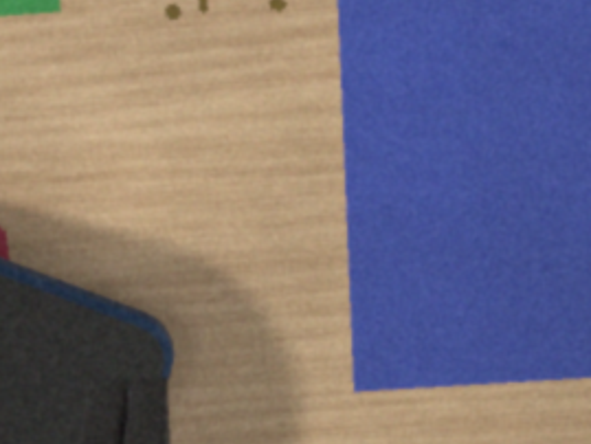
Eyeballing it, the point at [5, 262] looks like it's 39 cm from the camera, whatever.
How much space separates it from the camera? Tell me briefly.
Estimated at 20.6 cm.
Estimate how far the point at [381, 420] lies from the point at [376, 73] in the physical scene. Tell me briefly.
Just about 8.4 cm.
